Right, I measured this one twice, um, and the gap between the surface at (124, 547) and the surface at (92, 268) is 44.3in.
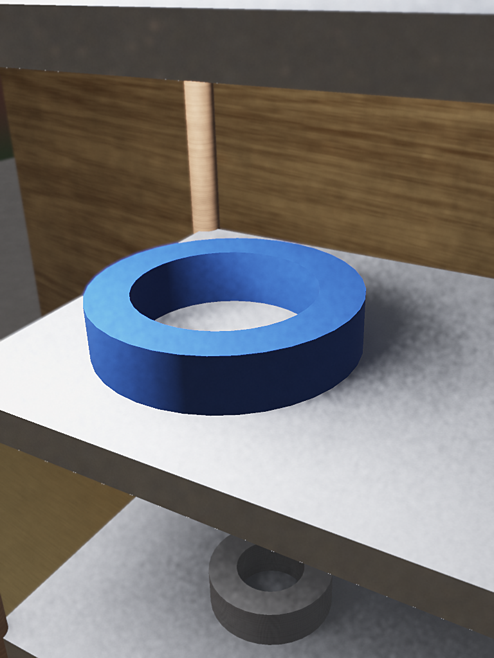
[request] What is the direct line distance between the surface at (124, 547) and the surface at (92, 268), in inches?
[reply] 44.3
